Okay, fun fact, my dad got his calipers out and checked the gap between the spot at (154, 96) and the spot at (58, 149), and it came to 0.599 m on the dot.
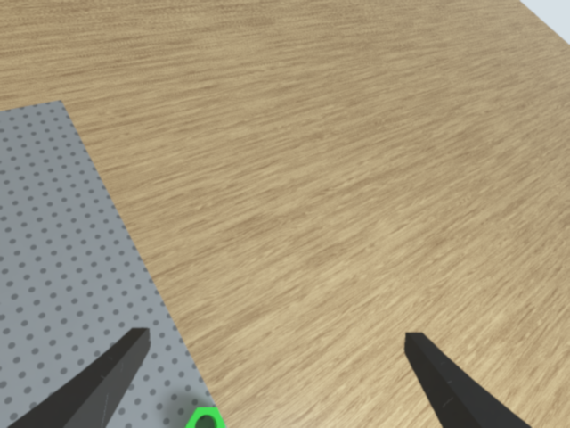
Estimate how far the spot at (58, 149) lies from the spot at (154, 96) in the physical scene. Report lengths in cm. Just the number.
59.9
